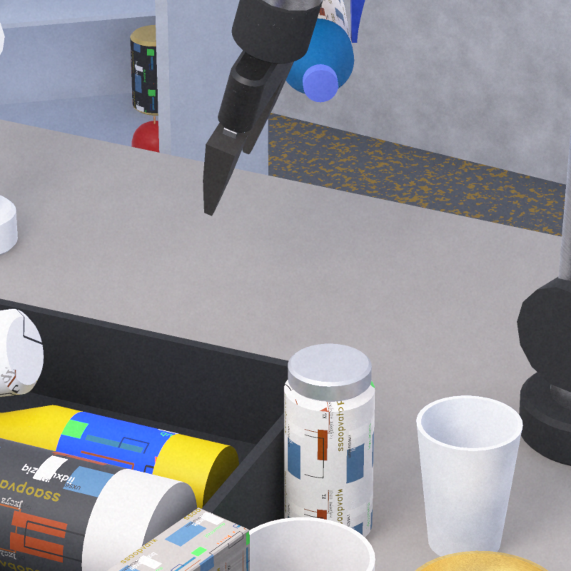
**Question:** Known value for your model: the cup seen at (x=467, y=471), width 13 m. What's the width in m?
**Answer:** It looks closer to 0.06 m, so I'd double-check that 13 m.

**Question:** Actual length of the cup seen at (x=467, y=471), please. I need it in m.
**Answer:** 0.1 m

